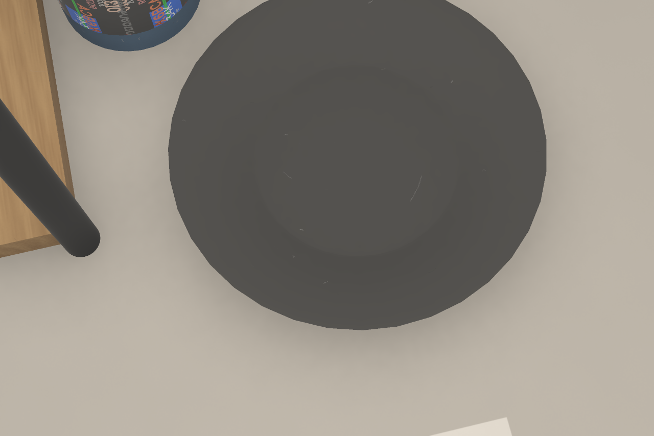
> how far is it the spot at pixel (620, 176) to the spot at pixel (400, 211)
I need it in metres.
They're about 0.097 m apart.
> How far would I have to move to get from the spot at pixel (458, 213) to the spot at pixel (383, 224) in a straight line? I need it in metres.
I get 0.032 m.
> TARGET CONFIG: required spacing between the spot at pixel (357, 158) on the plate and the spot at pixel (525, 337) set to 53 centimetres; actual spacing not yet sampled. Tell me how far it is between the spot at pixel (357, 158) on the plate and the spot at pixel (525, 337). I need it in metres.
~0.104 m
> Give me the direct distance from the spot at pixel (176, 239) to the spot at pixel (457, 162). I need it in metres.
That's roughly 0.125 m.
